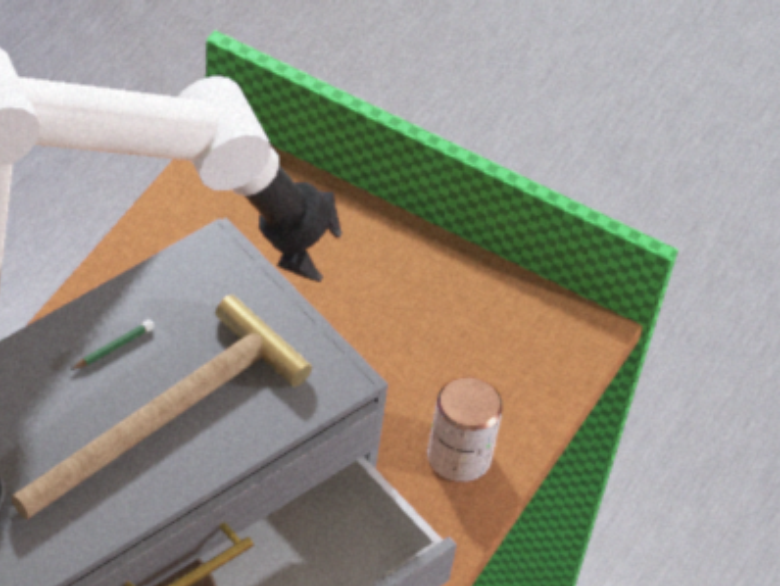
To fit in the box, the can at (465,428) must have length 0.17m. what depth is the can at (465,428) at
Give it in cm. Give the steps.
Real size ~ 12.0 cm
Endpoints: (453, 478), (475, 379)
Size in pixels = sqrt((475 - 453)**2 + (478 - 379)**2) = 101 px
Focal length ~ 2220 px
Depth = focal length * real size / size in pixels = 2220 * 12.0 / 101 = 263.8 cm
